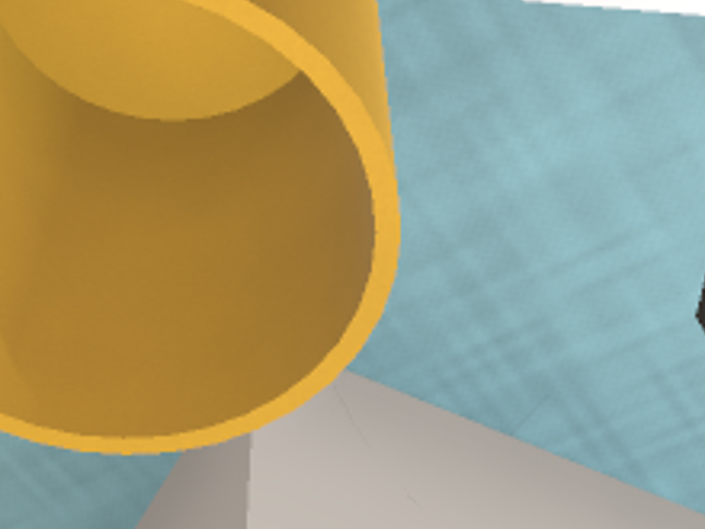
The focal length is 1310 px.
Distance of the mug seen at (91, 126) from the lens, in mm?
239 millimetres
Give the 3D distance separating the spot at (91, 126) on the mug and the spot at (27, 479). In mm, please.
108 millimetres
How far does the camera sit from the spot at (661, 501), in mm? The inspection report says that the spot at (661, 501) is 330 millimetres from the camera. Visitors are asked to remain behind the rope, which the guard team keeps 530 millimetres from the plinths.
330 millimetres
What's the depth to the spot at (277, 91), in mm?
258 millimetres
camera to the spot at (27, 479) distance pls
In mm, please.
327 millimetres
